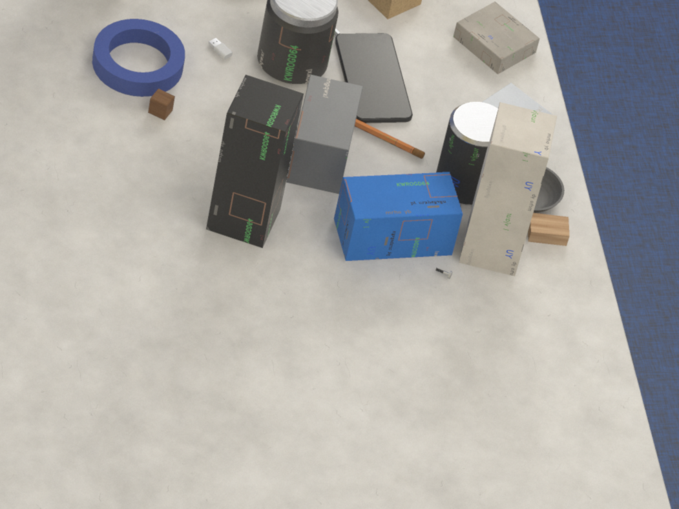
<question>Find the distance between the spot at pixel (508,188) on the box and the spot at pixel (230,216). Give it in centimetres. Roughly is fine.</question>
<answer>approx. 33 cm</answer>
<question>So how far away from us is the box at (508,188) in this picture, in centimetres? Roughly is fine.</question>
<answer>approx. 369 cm</answer>
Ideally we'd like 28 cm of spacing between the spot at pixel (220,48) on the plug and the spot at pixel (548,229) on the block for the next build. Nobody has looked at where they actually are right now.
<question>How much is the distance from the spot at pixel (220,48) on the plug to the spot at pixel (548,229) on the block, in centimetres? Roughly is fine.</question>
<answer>approx. 48 cm</answer>
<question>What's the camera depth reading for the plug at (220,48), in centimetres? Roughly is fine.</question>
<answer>approx. 396 cm</answer>
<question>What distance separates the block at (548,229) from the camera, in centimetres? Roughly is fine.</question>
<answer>approx. 383 cm</answer>
